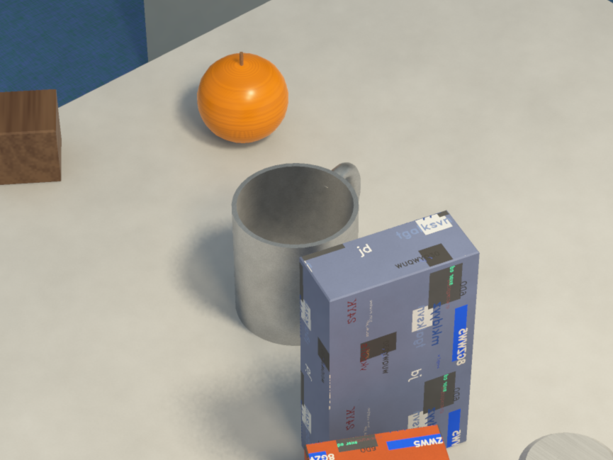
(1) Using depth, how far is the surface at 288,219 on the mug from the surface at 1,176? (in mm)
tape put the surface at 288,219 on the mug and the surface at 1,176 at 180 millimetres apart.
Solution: That's given as 180 millimetres.
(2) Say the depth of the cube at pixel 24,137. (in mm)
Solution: The depth is 1170 millimetres.
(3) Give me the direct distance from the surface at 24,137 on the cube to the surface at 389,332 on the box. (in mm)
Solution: I get 302 millimetres.
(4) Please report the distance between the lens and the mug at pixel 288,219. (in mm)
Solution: 1121 millimetres.
